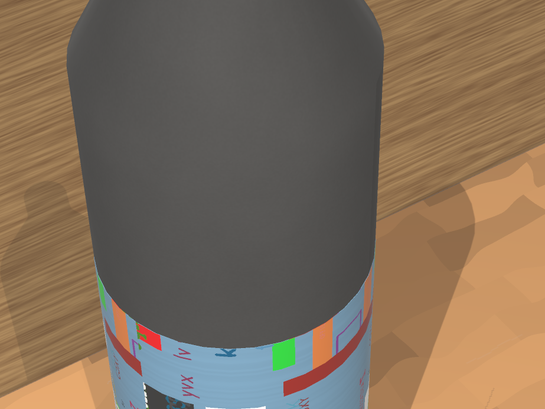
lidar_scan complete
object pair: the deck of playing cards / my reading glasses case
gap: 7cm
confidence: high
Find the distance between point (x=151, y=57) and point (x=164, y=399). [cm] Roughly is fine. 13cm
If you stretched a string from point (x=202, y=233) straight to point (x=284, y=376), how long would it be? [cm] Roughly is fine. 7cm
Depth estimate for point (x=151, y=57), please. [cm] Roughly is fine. 40cm
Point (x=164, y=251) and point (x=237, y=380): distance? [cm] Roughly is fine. 6cm
